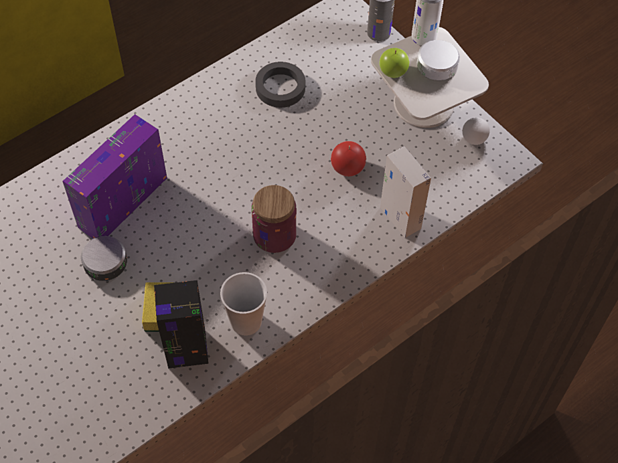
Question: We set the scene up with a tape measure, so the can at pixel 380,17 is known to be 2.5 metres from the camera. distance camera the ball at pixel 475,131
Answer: 2.37 metres.

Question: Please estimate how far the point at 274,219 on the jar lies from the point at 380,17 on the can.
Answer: 0.65 metres.

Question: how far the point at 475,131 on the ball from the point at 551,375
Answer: 0.66 metres.

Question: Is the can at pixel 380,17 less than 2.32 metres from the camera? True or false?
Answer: False.

